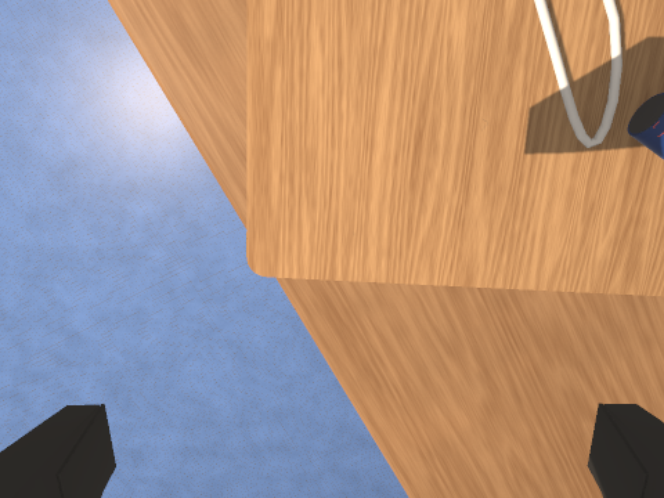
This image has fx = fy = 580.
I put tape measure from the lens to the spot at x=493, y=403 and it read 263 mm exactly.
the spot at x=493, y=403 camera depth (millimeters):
263
